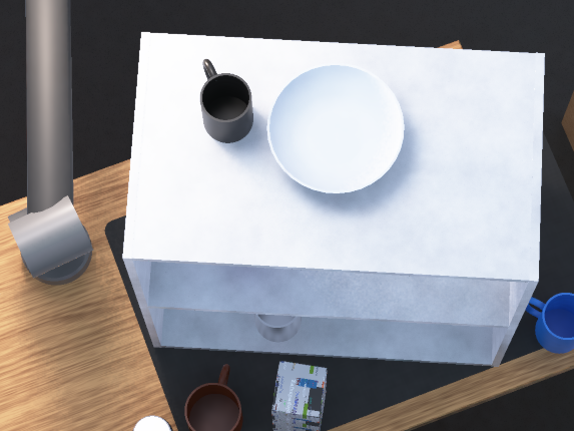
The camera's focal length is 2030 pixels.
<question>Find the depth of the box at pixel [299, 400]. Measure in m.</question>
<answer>Estimated at 2.88 m.</answer>
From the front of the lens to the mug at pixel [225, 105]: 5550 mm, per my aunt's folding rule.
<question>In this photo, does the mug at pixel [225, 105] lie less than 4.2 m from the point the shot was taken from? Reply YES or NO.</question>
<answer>NO.</answer>
